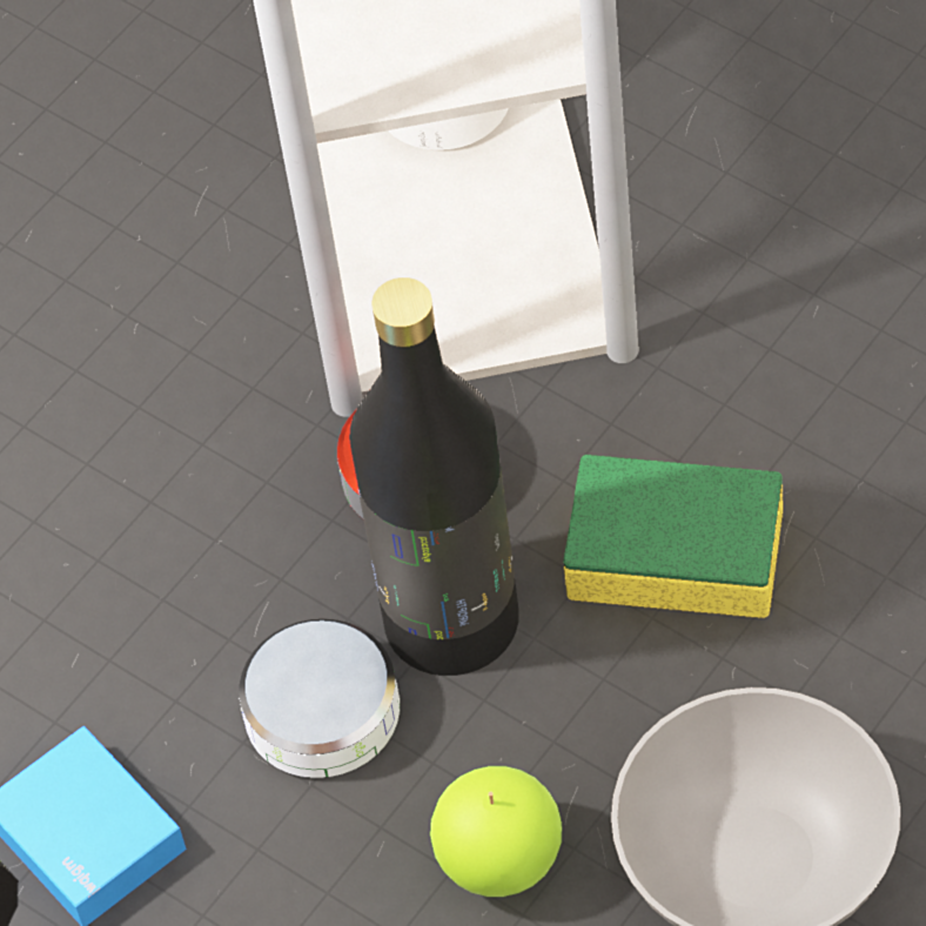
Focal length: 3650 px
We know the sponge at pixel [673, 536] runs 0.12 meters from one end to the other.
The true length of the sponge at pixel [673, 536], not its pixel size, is 0.12 meters.
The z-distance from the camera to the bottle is 1.94 meters.
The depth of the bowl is 2.04 meters.
